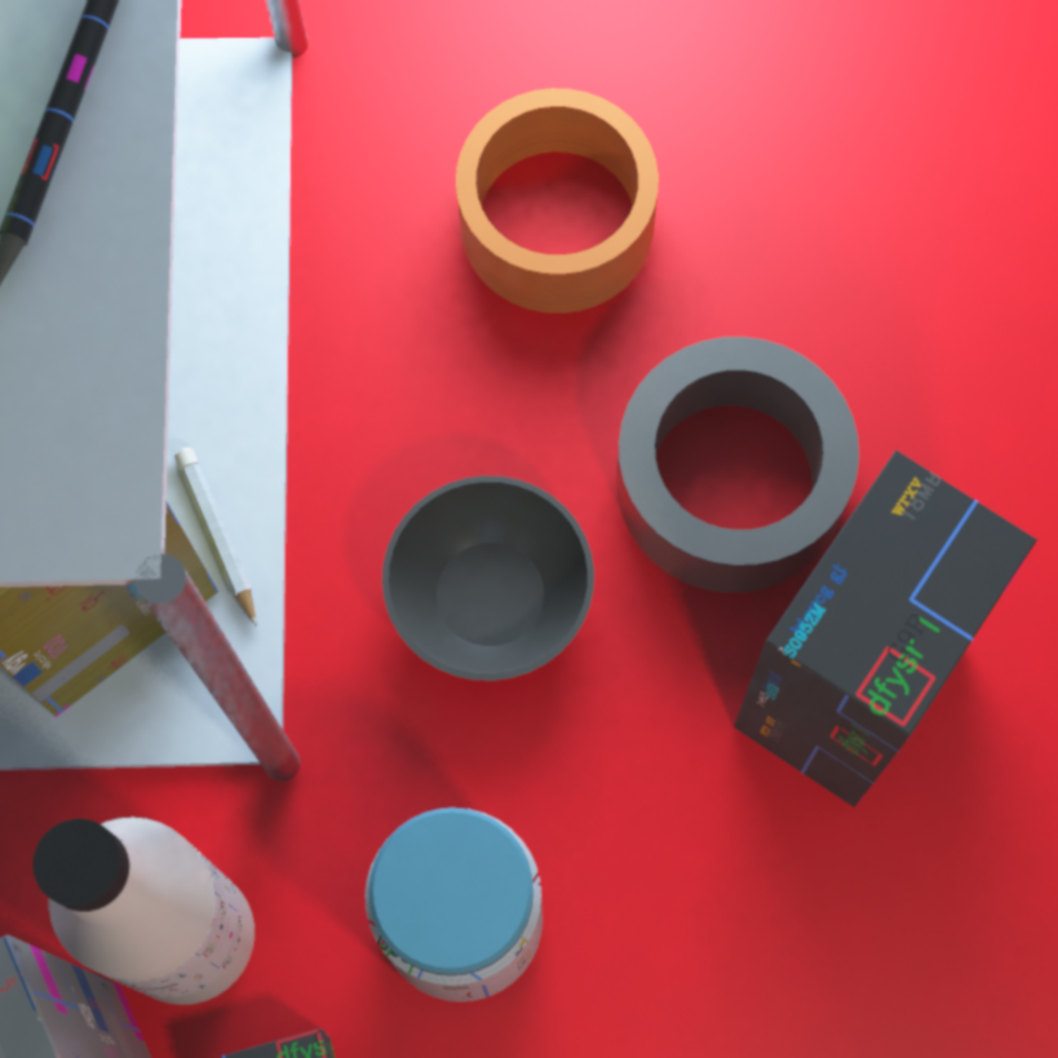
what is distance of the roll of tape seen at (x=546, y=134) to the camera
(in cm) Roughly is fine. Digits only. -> 107
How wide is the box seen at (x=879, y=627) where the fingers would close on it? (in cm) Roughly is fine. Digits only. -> 6
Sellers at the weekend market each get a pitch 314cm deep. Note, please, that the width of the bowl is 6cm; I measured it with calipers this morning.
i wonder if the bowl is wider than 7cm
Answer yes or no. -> No
